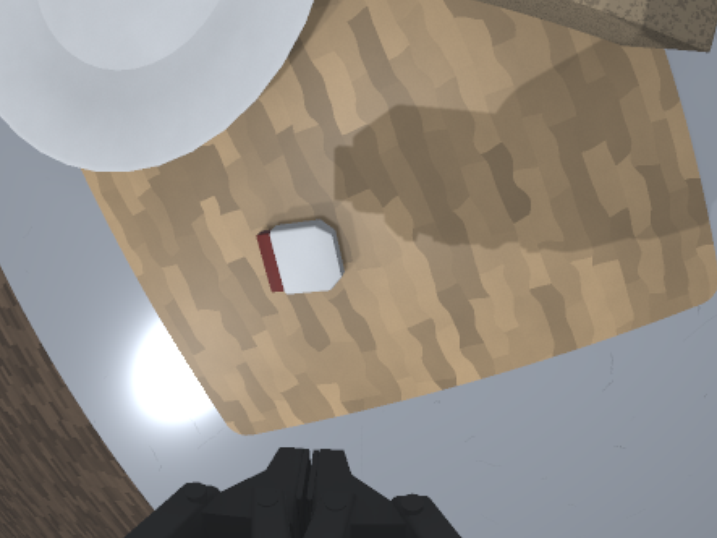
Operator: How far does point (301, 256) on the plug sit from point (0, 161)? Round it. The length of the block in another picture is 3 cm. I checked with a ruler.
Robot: about 19 cm
